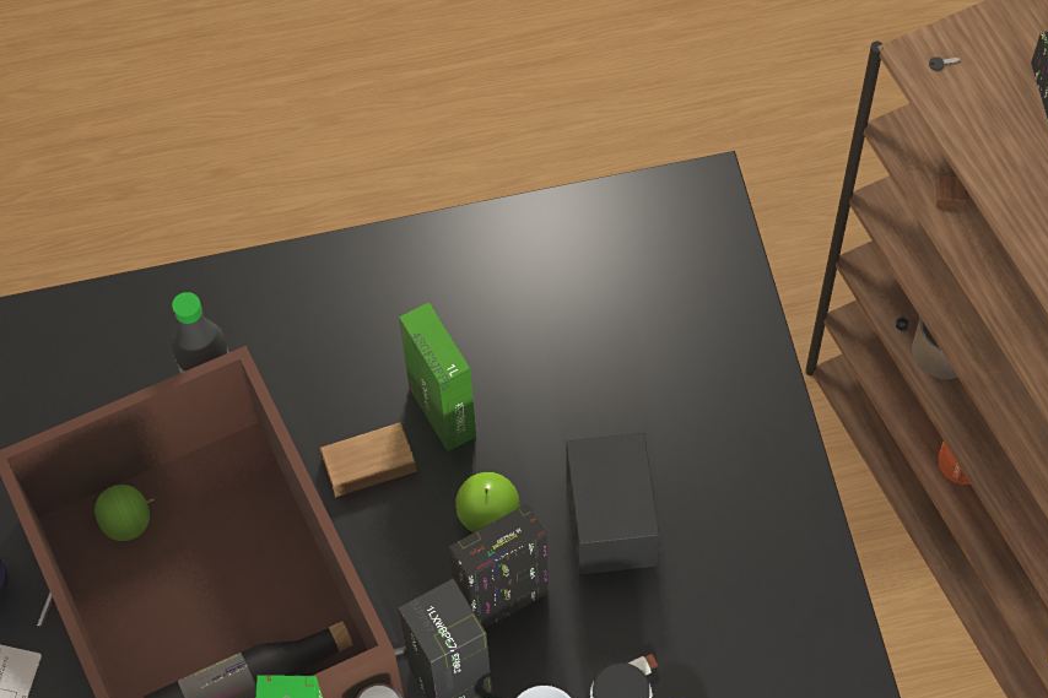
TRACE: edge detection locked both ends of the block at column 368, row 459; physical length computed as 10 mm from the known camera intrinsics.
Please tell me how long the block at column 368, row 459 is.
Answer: That 10 mm doesn't fit this picture. I'd estimate 10 cm.
